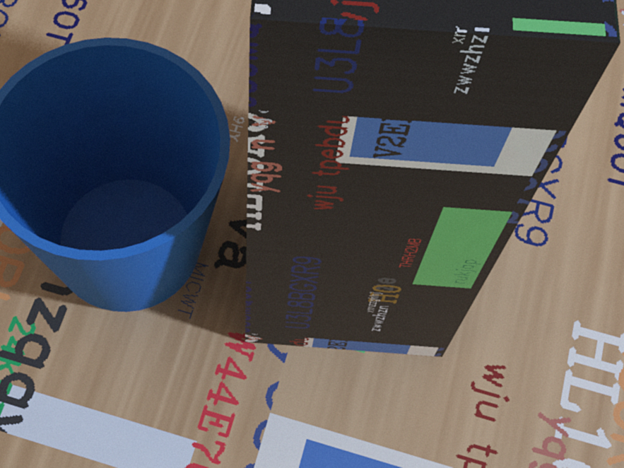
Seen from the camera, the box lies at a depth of 22.3 cm.
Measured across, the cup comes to 8.1 cm.
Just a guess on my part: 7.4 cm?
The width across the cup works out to 8.1 cm.
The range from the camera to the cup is 39.1 cm.
